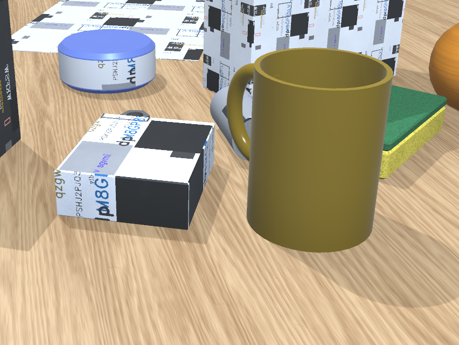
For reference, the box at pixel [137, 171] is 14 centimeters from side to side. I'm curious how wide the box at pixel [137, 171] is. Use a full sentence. The span of the box at pixel [137, 171] from edge to edge is 14 centimeters.
